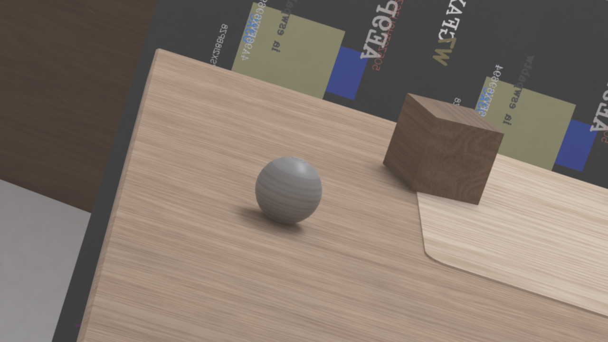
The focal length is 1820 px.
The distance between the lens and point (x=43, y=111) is 3927 millimetres.
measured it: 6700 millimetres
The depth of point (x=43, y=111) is 6700 millimetres.
